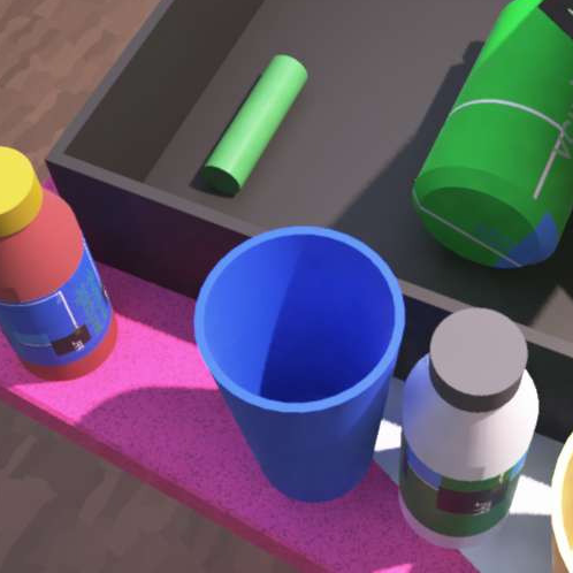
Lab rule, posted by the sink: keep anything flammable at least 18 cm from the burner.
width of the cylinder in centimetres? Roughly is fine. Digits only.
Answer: 2
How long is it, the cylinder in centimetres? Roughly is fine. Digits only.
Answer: 8
